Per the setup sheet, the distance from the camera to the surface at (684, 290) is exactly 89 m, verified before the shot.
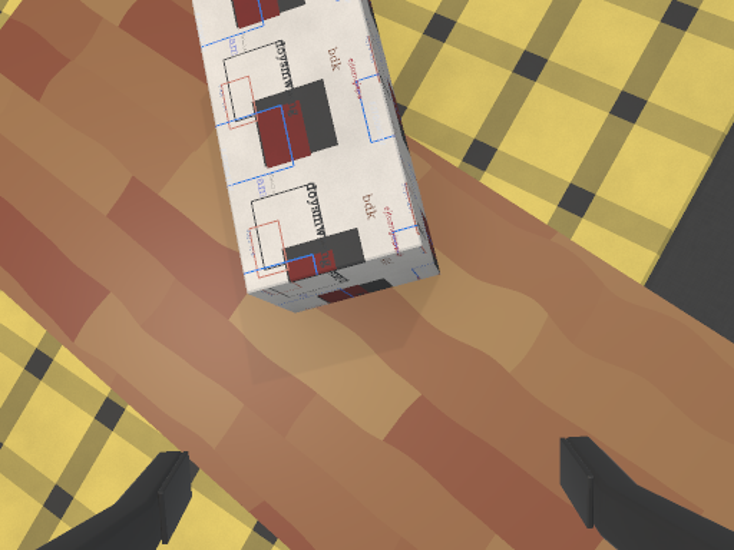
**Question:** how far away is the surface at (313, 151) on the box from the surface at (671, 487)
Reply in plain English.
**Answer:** Roughly 21.6 cm.

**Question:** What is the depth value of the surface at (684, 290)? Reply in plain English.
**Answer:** About 89.3 cm, going by the photo. Is 89 m a typo?

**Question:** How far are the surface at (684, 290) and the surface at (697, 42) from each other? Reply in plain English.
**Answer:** I get 61.8 cm.

